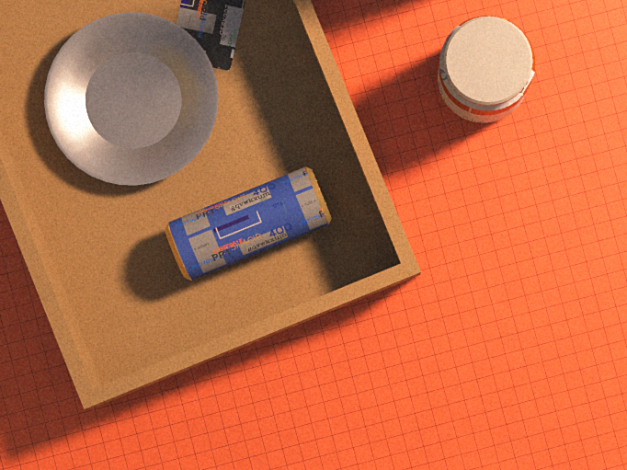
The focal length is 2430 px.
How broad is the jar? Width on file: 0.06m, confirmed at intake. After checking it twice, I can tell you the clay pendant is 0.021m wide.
0.06m
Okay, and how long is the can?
0.1m end to end.
